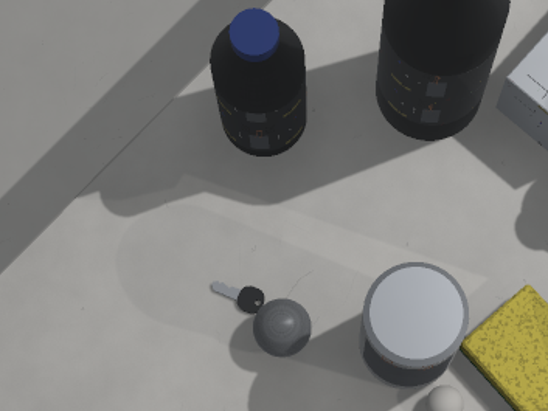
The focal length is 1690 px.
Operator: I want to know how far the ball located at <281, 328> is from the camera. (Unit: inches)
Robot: Approximately 44.1 in.
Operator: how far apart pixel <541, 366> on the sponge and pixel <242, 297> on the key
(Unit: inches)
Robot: Approximately 8.2 in.
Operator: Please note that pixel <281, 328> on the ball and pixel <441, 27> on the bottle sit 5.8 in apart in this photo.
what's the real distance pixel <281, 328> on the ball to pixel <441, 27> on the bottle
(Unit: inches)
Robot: 5.8 in.
